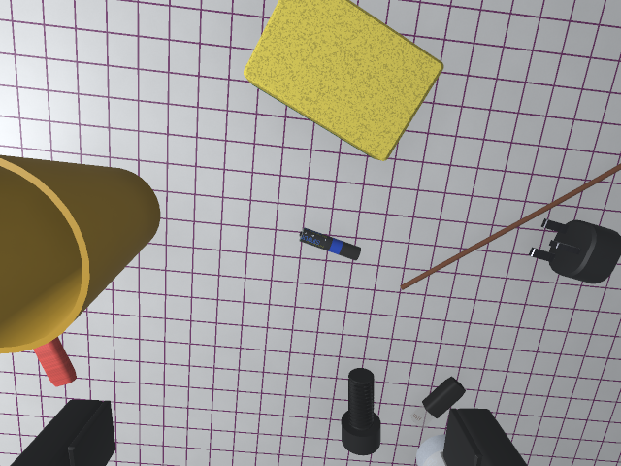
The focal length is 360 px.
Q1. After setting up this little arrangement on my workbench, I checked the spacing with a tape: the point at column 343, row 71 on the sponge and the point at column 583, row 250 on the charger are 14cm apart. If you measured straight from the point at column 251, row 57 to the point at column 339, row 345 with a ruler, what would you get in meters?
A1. Straight line: 0.153 m.

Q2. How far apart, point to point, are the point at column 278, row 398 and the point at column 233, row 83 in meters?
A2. It comes to 0.175 m.

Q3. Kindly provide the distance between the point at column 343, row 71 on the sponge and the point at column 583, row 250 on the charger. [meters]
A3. Straight line: 0.14 m.

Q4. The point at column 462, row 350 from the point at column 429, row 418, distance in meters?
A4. 0.044 m

